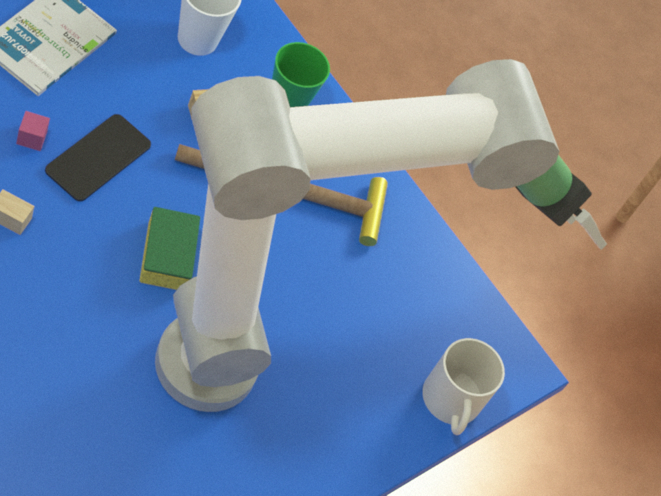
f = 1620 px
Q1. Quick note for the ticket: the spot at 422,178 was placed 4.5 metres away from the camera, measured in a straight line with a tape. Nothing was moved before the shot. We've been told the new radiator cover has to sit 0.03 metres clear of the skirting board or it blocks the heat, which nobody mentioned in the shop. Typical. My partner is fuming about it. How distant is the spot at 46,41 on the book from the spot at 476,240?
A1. Approximately 1.59 metres

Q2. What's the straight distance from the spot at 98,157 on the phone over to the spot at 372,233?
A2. Approximately 0.55 metres

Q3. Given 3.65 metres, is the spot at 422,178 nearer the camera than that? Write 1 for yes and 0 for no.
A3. 0

